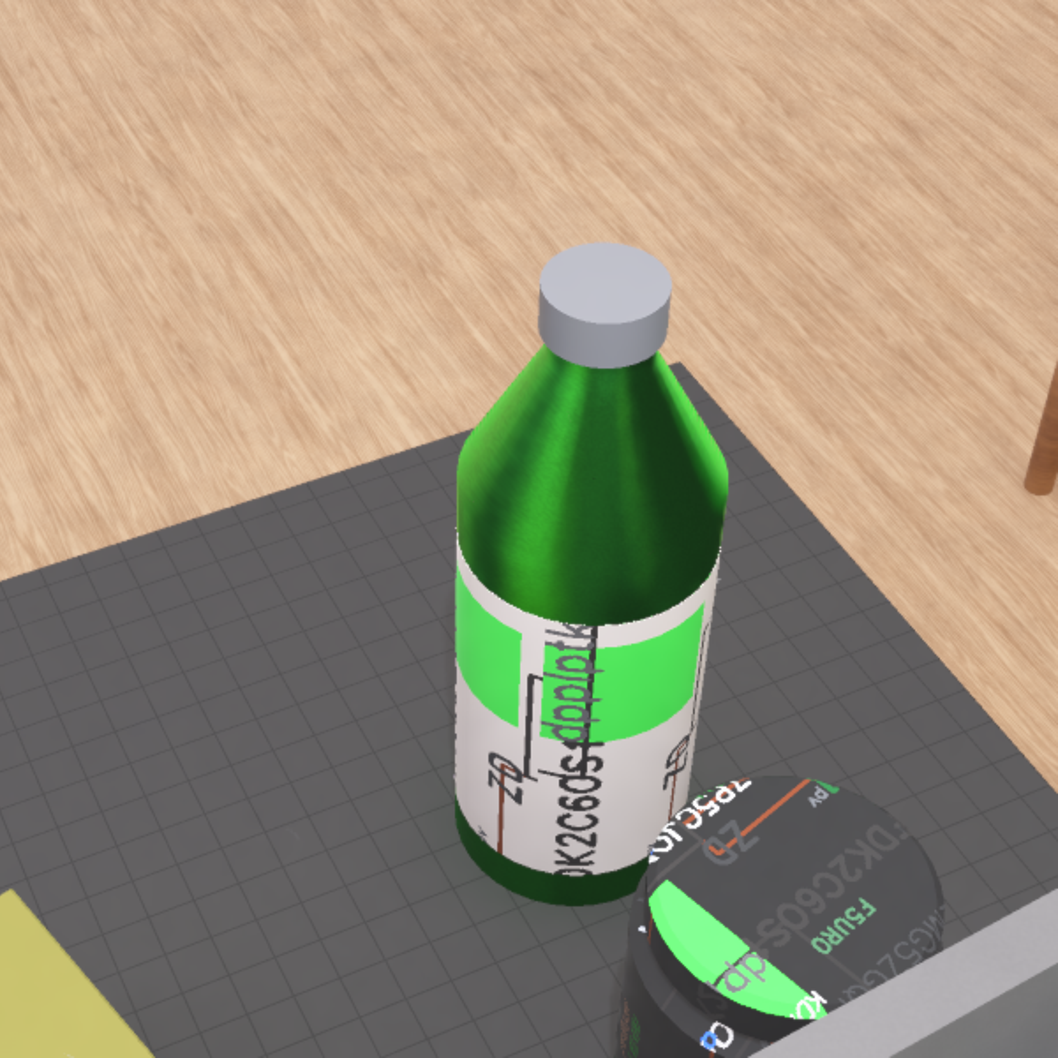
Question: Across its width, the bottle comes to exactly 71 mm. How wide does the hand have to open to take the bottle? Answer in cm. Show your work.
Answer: Actual span = 7.1 cm, as given
Answer: 7.1 cm
